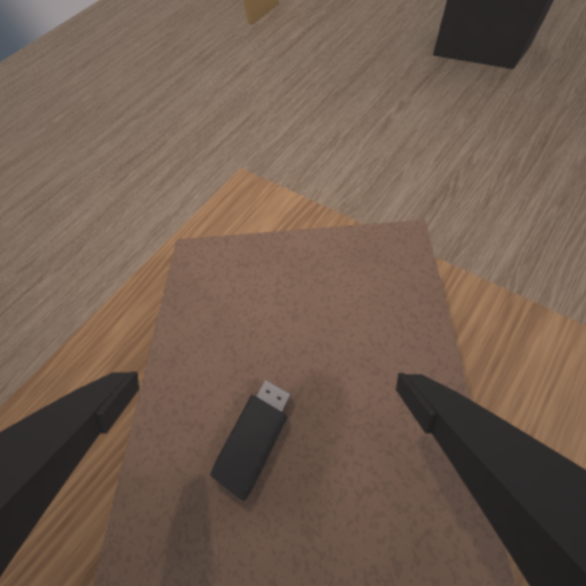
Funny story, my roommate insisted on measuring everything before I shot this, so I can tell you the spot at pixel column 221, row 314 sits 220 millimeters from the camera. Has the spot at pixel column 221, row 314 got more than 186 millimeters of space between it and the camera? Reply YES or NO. YES
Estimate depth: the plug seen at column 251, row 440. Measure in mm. Roughly 171 millimeters
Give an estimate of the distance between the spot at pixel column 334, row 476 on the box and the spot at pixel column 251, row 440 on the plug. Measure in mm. Roughly 51 millimeters
